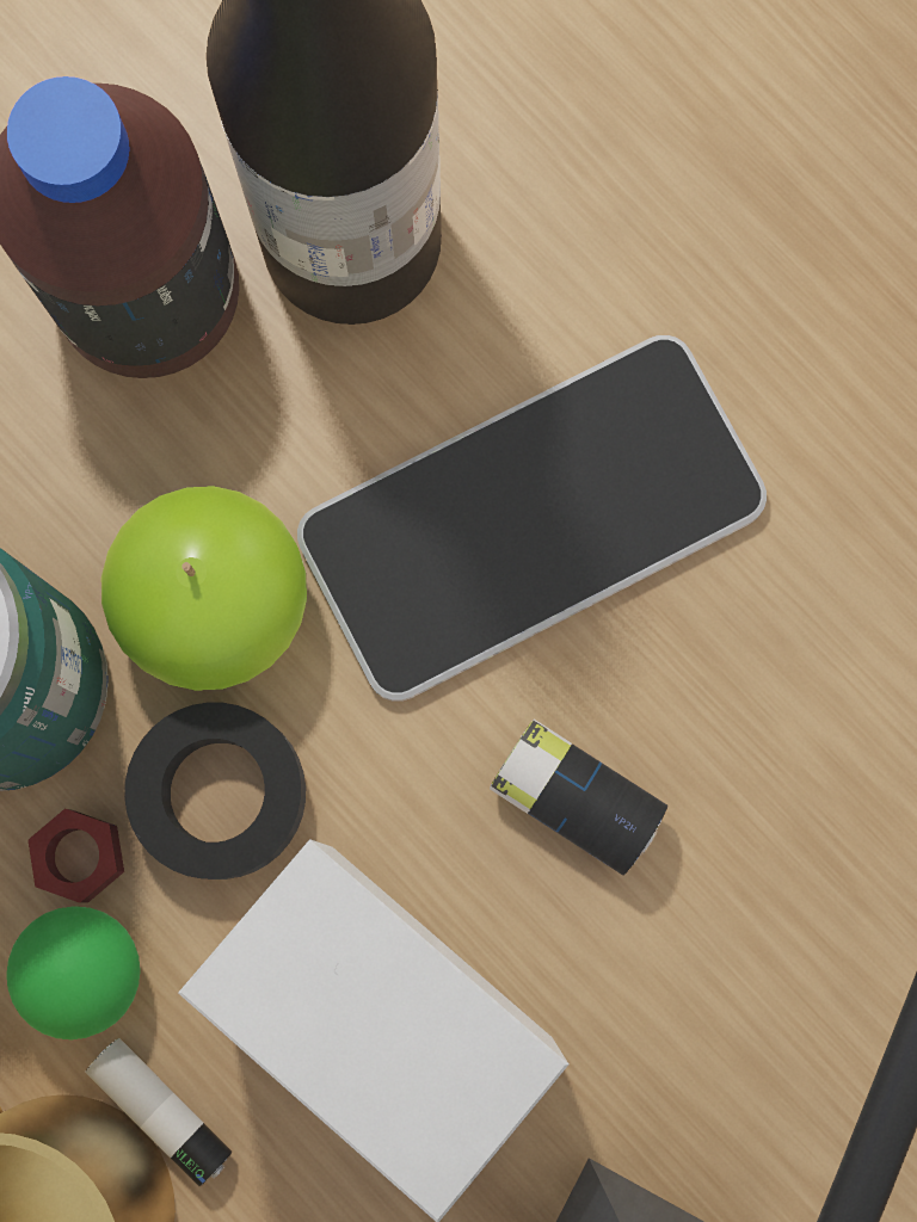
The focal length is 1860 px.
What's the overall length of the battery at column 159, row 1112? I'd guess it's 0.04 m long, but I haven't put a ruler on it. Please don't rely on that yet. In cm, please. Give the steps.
Depth ≈ 56.6 cm
Edge pixels: (100, 1053), (219, 1172)
Apparent size = √((219 − 100)² + (1172 − 1053)²) = 168 px
True size = depth × apparent size ÷ focal length = 56.6 × 168 ÷ 1860 = 5.1 cm
